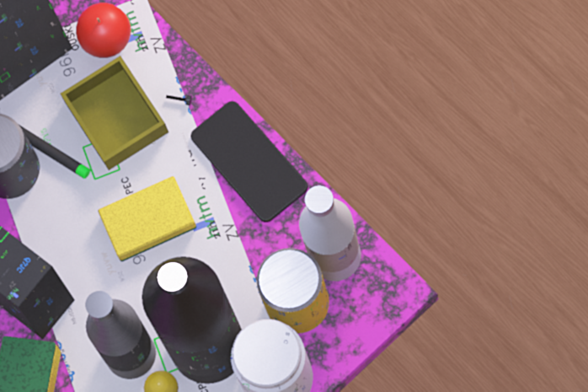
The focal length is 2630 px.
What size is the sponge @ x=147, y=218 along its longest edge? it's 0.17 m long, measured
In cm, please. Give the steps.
Real span ~ 17.0 cm, as given
Answer: 17.0 cm
